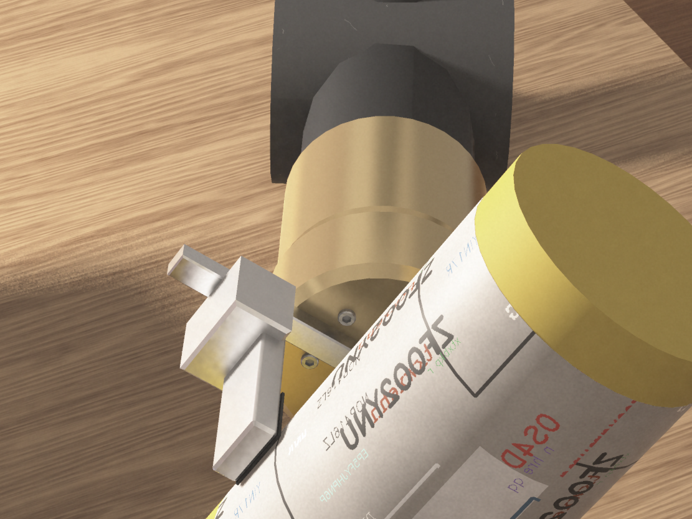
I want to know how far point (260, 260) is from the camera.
About 1058 millimeters

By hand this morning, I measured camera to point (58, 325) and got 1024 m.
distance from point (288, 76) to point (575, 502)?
About 237 millimeters

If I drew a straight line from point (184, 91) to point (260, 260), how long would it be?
About 127 millimeters

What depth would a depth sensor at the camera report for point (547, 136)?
About 1128 millimeters

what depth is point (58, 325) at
It looks closer to 1024 millimeters, so I'd double-check that 1024 m.

